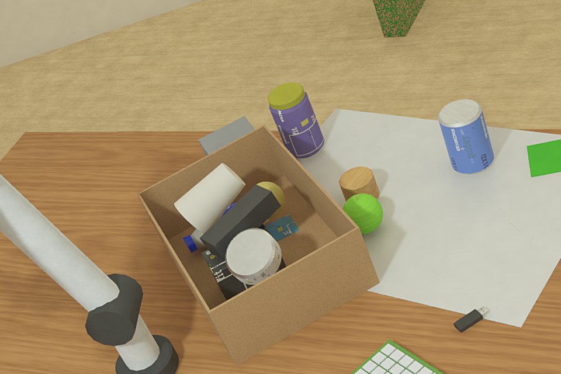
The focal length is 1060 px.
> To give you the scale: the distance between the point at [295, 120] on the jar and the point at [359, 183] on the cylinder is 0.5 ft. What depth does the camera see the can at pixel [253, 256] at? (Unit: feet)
4
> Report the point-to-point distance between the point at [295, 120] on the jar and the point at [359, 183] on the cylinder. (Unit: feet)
0.5
